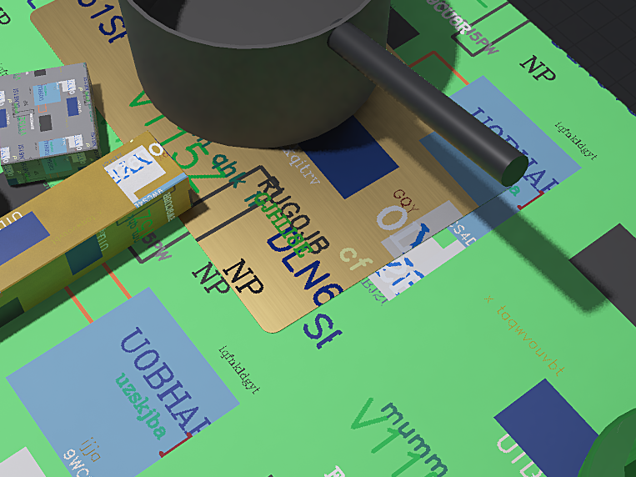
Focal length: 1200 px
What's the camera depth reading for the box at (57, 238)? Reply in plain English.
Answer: Its depth is about 79 cm.
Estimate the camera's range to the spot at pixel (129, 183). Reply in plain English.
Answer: Estimated at 81.2 cm.
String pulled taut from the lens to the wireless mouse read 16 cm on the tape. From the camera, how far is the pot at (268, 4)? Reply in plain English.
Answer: Approximately 94.1 cm.
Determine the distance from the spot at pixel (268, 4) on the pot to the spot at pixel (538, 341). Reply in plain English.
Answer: Roughly 34.6 cm in a straight line.
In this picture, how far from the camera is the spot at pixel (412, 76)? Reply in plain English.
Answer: About 74.5 cm from the camera.
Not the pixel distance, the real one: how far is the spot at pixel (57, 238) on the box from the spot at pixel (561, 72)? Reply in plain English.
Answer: About 39.7 cm.
